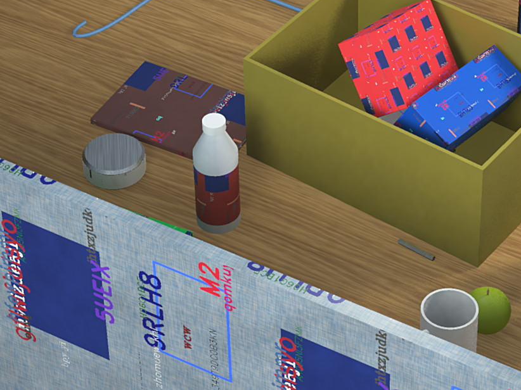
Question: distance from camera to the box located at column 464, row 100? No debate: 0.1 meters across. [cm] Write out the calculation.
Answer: Real size: about 10.0 cm (your figure)
Edge pixels: (443, 80), (480, 129)
Size in pixels = sqrt((480 - 443)^2 + (129 - 80)^2) = 61 px
Focal length: about 2260 px
Depth = focal length * real size / size in pixels = 2260 * 10.0 / 61 = 370.5 cm
